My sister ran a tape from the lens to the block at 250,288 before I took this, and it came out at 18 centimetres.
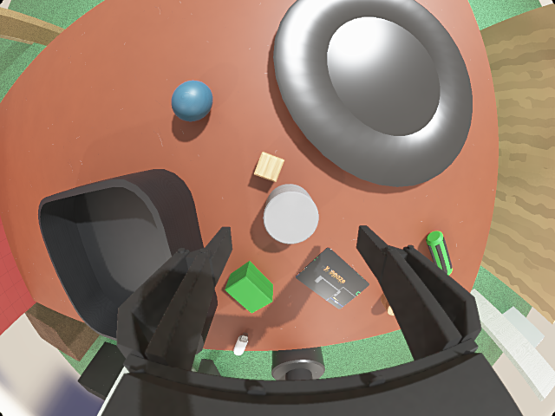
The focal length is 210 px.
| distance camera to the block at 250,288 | 18 centimetres |
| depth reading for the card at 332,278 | 21 centimetres |
